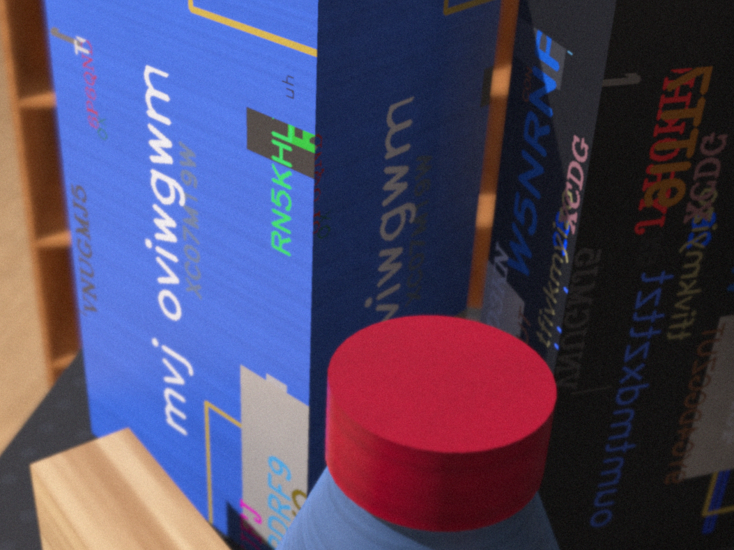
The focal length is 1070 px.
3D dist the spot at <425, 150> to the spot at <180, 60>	58 millimeters
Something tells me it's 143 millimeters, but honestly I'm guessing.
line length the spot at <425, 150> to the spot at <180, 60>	58 millimeters
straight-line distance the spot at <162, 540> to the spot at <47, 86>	1007 millimeters
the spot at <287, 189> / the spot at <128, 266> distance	73 millimeters
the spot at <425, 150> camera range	244 millimeters
